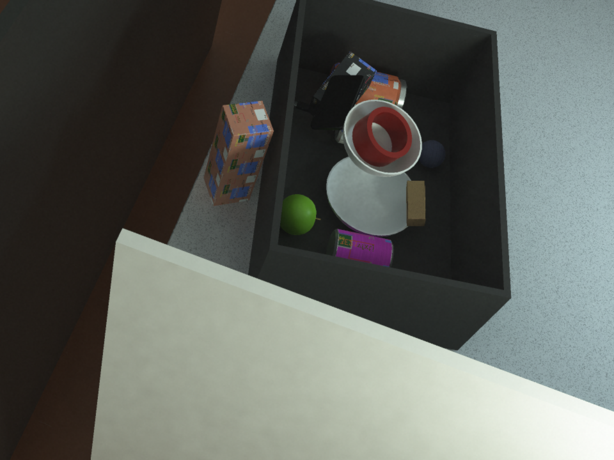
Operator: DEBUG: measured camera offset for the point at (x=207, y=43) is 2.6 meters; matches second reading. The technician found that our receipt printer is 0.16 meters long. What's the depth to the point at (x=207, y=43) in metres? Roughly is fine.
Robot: 2.6 meters.
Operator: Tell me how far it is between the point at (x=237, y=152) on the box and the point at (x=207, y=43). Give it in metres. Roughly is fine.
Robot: 1.4 meters.
